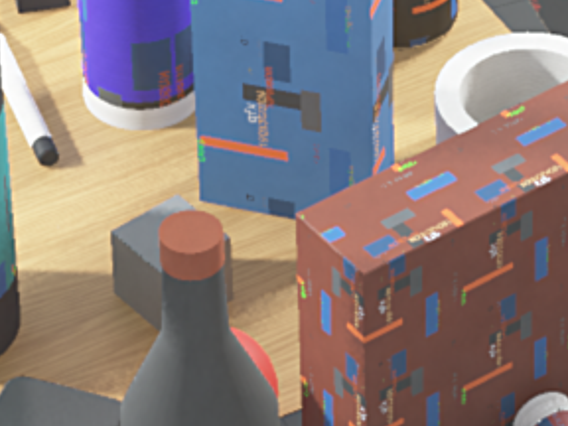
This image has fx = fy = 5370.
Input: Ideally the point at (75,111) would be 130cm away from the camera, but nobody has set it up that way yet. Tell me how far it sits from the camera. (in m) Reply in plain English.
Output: The point at (75,111) has a depth from the camera of 3 m.
